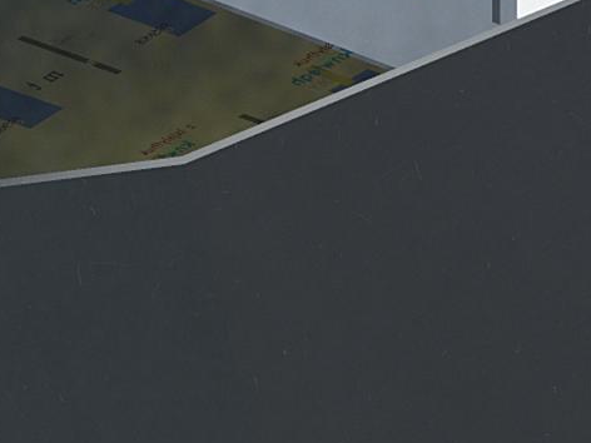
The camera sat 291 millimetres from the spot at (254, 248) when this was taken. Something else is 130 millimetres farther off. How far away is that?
It works out to 421 millimetres.
